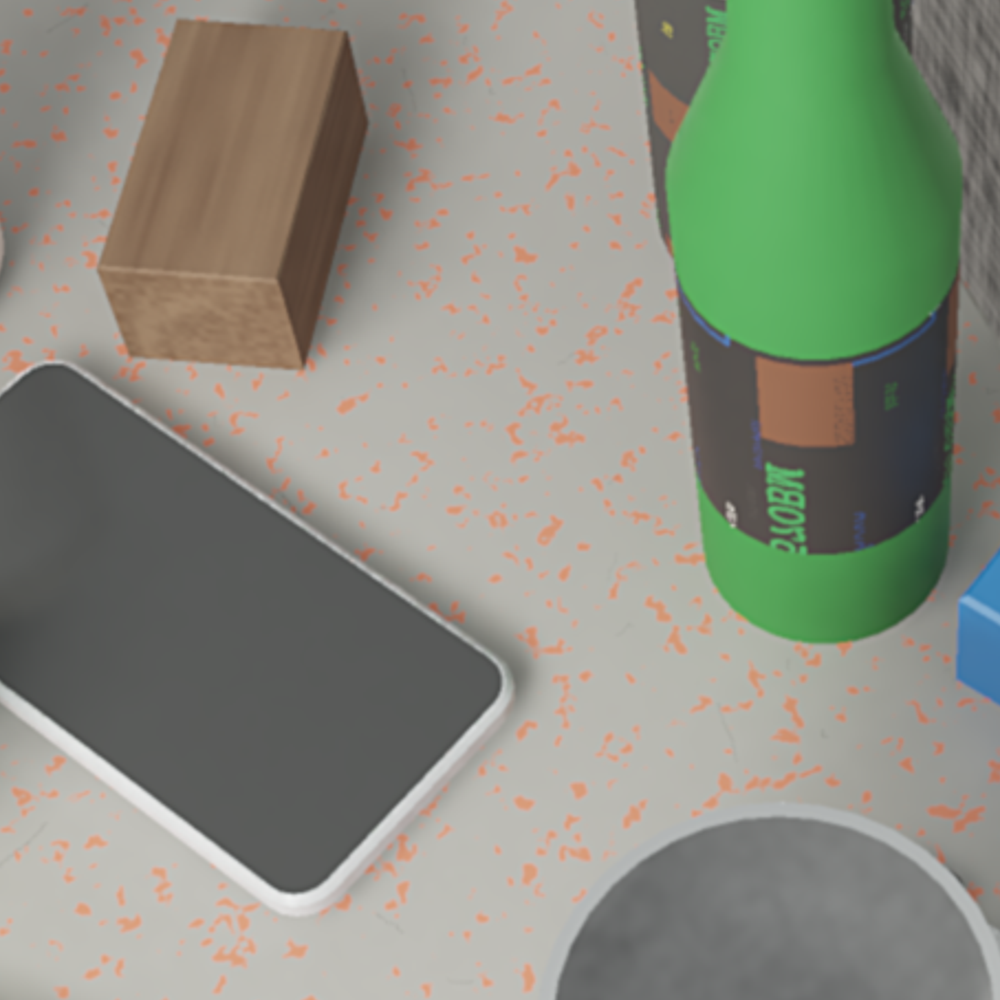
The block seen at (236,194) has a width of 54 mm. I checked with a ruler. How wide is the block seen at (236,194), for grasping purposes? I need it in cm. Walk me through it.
True span = 5.4 cm (from the question)
Answer: 5.4 cm
